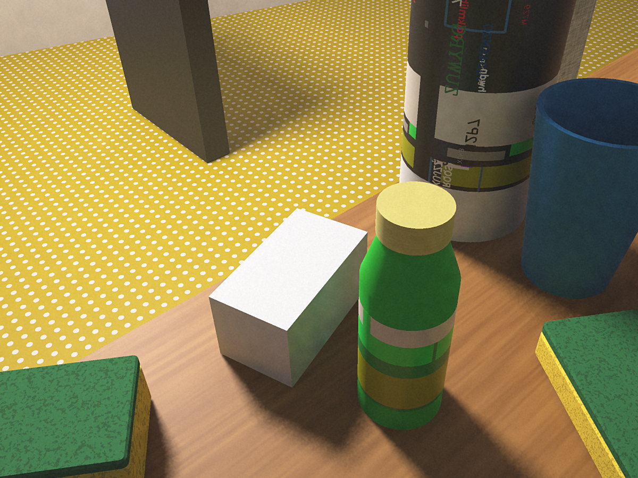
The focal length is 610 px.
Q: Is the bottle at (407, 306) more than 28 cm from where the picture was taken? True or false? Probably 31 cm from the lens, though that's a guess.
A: False
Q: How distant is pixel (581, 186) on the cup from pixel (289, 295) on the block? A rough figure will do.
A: 15 cm
